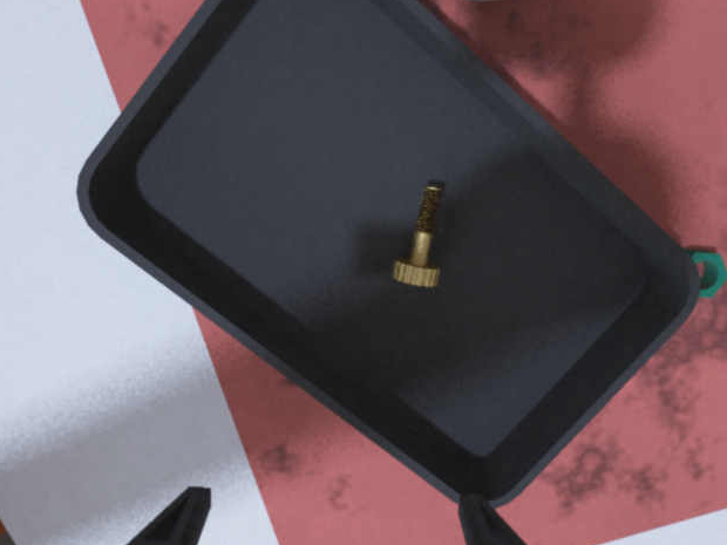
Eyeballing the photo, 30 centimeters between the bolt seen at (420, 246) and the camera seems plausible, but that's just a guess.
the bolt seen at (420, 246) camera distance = 24 centimeters
